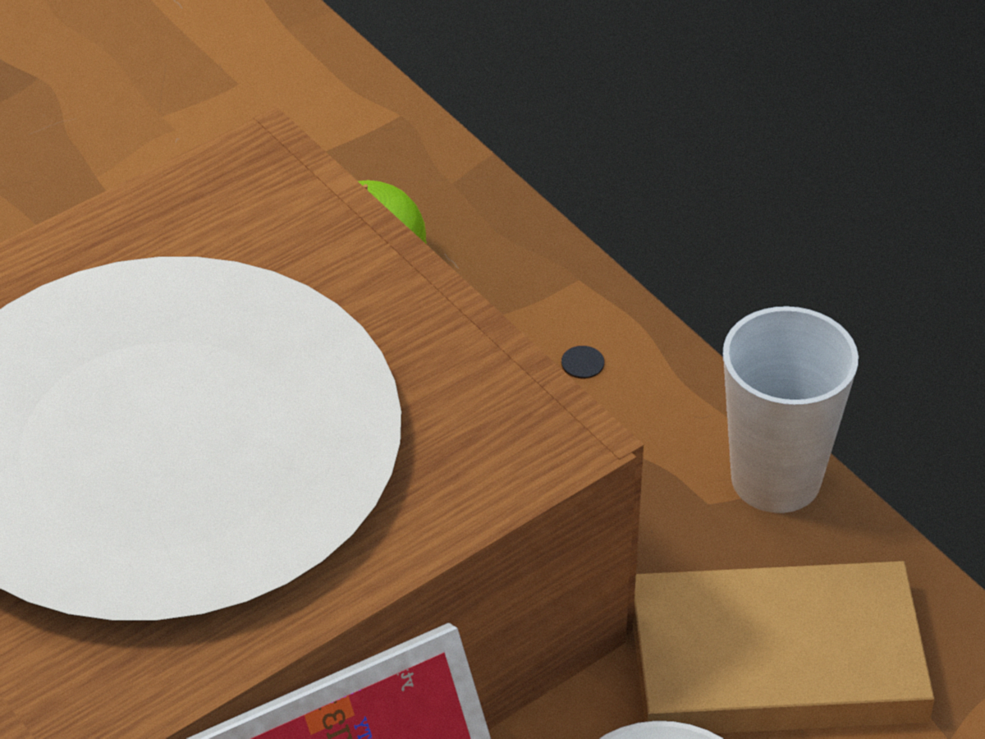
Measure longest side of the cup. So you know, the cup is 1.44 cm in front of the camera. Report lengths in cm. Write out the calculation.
1.44 cm can't be right, so I'll go by the picture.
Depth ~ 143.6 cm
Endpoints: (790, 307), (790, 511)
Size in pixels = 511 - 307 = 204 px
Focal length ~ 2620 px
Actual size = depth * size in pixels / focal length = 143.6 * 204 / 2620 = 11.2 cm
